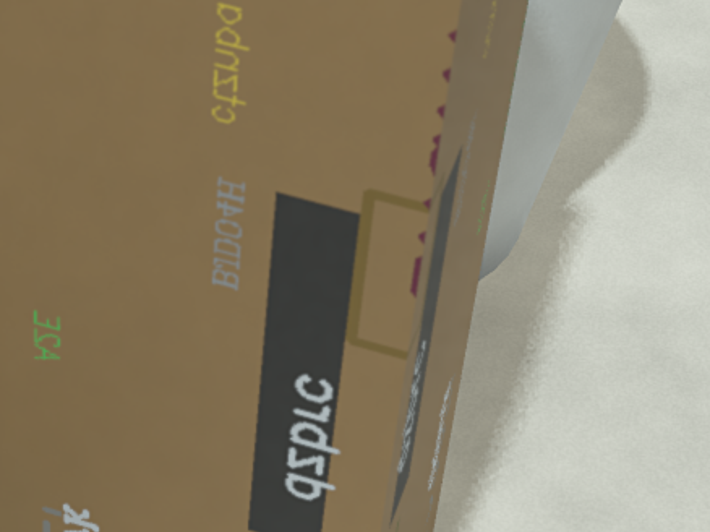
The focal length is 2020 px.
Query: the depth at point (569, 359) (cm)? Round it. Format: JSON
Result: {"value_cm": 49}
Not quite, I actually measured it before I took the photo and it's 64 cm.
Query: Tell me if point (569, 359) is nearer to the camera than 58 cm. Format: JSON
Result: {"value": false}
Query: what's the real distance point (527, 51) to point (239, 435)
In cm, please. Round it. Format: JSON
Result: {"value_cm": 19}
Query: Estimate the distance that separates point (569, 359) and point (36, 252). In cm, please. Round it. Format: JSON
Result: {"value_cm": 27}
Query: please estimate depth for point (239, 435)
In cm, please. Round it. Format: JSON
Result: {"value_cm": 43}
